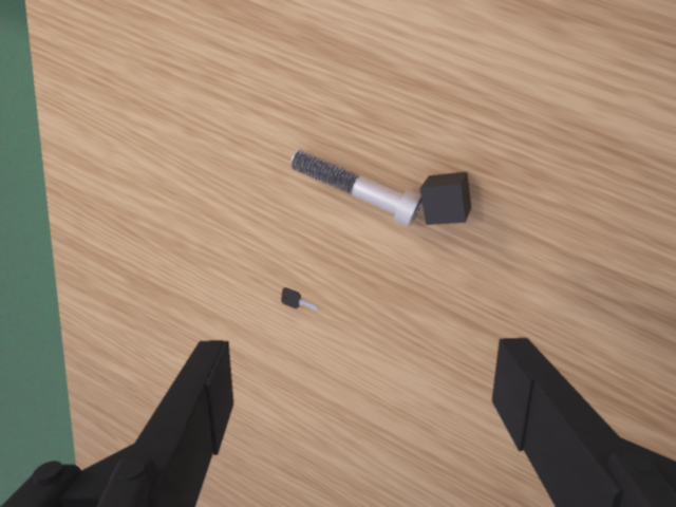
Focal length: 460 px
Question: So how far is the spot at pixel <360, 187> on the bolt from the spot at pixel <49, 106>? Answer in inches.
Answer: 15.6 inches.

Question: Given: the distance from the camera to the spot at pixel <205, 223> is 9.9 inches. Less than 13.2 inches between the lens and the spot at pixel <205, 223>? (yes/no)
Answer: Yes.

